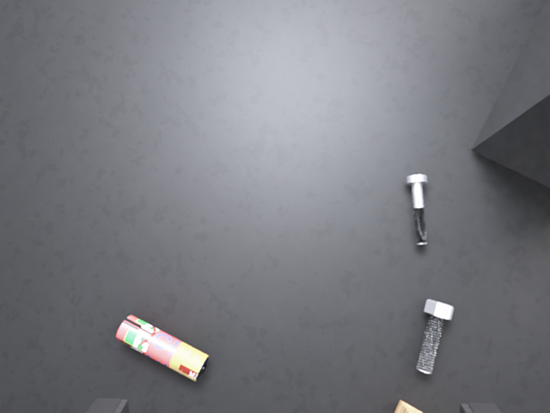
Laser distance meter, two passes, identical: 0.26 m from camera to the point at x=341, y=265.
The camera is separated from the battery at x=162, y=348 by 0.245 m.
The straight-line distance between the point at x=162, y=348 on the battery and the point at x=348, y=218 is 0.146 m.
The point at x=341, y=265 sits 0.26 m from the camera.
